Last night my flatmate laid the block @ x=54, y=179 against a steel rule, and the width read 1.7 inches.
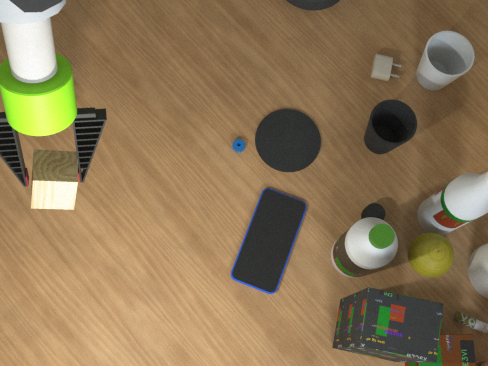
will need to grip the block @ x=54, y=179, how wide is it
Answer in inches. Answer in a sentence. No need to estimate: it's 1.7 inches.
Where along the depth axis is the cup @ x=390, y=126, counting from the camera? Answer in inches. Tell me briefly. 36.3 inches.
